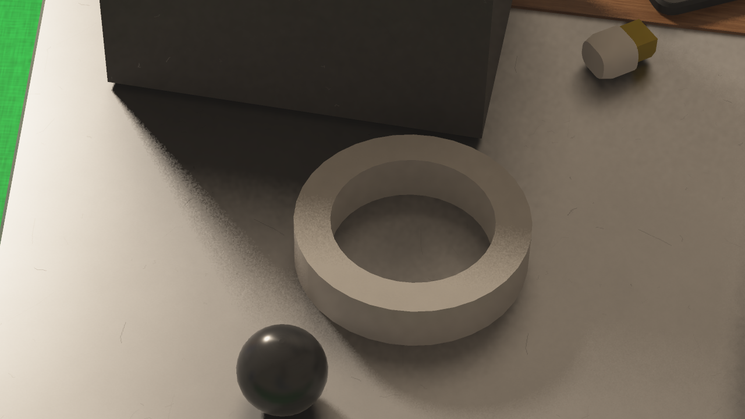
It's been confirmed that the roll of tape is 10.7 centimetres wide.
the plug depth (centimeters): 104.9
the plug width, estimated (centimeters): 2.4
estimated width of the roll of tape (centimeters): 10.7
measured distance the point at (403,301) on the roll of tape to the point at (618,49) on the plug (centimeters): 20.2
